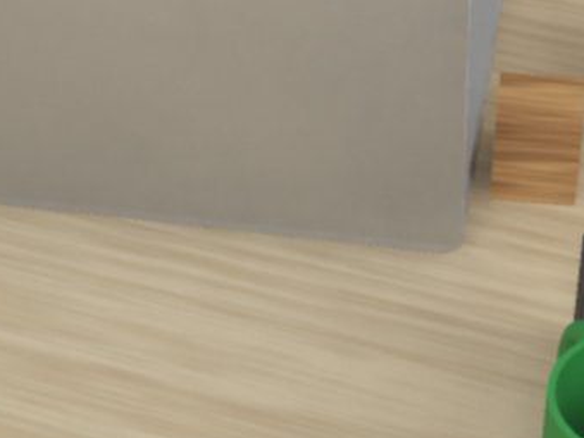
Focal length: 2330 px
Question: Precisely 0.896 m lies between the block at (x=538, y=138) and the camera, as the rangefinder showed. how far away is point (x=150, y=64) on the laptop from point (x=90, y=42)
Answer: Approx. 0.023 m.

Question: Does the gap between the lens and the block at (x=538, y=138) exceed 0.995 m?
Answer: Nope.

